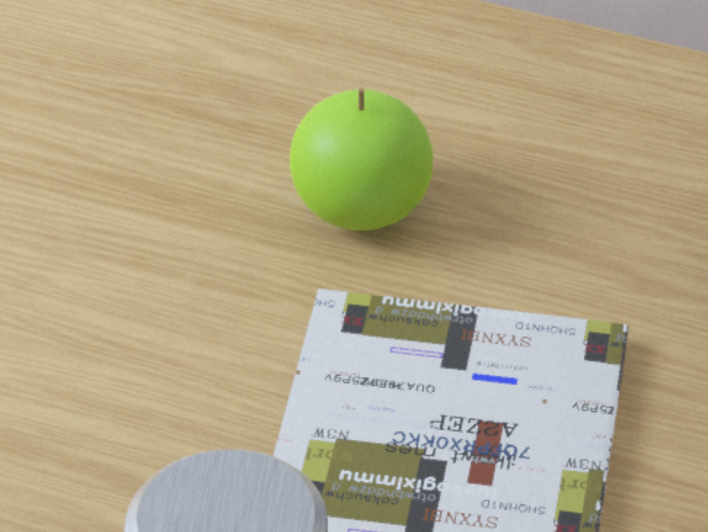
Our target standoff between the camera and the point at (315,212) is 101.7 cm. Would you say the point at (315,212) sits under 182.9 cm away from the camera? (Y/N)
Y
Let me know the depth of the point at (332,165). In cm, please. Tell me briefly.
117.7 cm from the camera.
